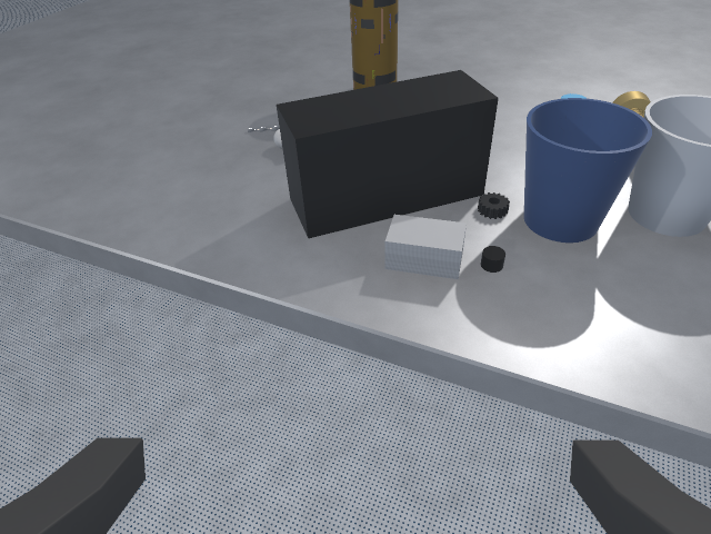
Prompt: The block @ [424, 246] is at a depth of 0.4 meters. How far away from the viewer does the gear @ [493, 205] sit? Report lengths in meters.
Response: 0.47

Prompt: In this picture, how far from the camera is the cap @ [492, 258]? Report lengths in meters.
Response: 0.41

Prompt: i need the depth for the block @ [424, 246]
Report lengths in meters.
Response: 0.4

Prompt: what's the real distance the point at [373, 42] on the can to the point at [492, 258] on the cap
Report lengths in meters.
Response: 0.34

